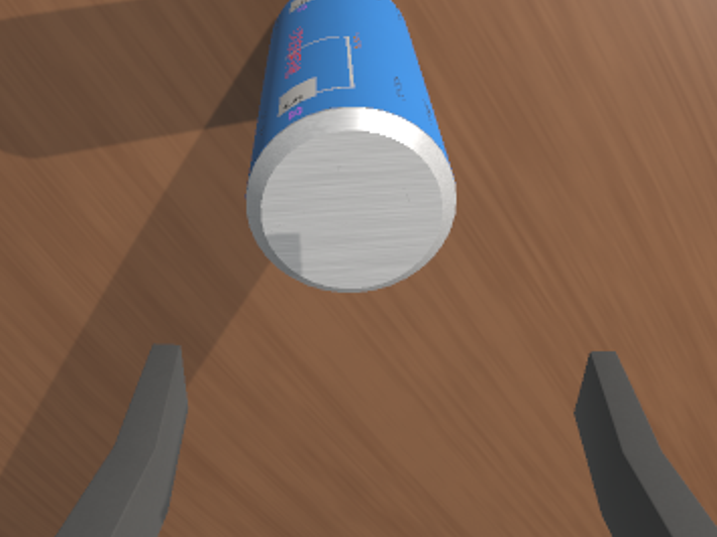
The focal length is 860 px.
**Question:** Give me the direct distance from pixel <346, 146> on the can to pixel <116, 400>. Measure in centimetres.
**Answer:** about 26.5 centimeters

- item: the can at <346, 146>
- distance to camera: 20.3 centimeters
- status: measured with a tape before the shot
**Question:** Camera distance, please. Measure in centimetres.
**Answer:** 20.3 centimeters

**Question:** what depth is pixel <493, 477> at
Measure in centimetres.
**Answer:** about 46.2 centimeters

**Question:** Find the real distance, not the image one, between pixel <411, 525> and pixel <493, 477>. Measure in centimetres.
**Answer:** about 5.8 centimeters

